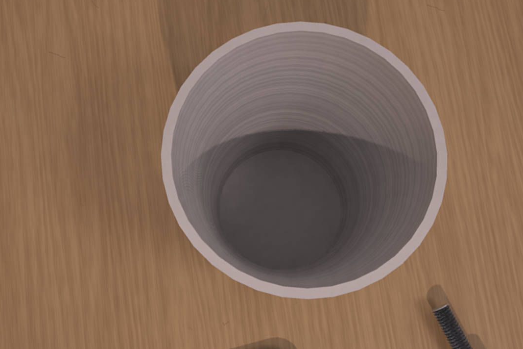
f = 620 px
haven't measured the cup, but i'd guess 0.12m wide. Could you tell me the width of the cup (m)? 0.09
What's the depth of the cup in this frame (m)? 0.28
